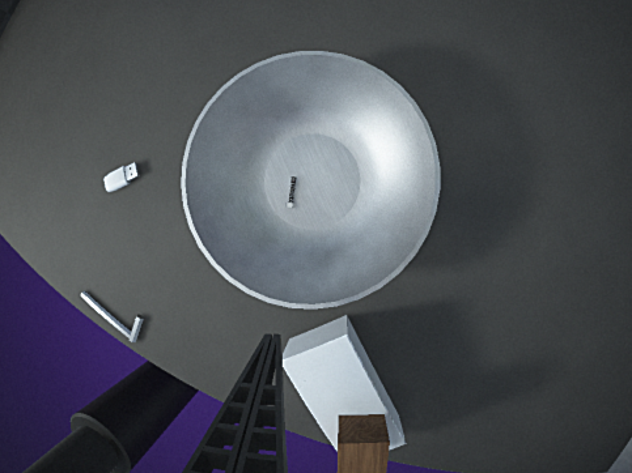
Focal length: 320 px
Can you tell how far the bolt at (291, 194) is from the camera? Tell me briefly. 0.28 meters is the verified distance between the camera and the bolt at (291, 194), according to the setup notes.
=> 0.28 meters.
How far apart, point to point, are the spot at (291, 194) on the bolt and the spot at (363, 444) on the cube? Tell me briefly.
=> I get 0.221 meters.
